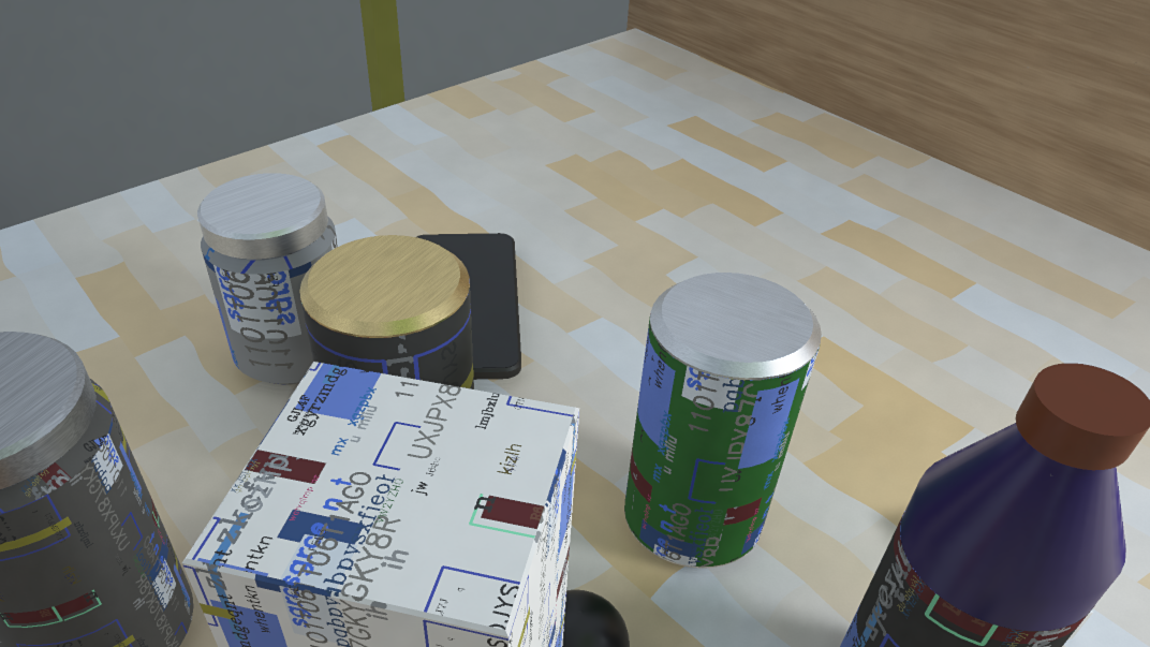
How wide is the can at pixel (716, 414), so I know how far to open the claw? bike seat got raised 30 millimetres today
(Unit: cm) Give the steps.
Distance ~ 36.3 cm
Endpoints: (640, 396), (788, 442)
Apparent span = sqrt((788 - 640)**2 + (442 - 396)**2) = 155 px
Focal length ~ 890 px
Actual span = distance * apparent span / focal length = 36.3 * 155 / 890 = 6.3 cm
